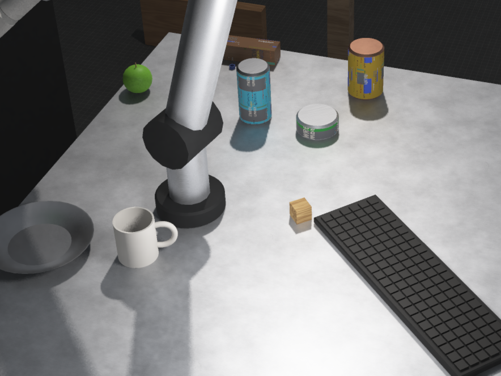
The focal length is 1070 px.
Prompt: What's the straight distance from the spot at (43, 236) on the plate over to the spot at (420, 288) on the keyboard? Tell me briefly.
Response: Just about 0.67 m.

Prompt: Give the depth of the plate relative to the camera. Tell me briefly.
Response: Depth: 1.88 m.

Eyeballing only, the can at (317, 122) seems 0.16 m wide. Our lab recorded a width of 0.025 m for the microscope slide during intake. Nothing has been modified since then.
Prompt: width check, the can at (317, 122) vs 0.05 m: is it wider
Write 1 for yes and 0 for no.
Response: 1

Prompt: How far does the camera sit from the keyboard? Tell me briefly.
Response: Maybe 1.74 m.

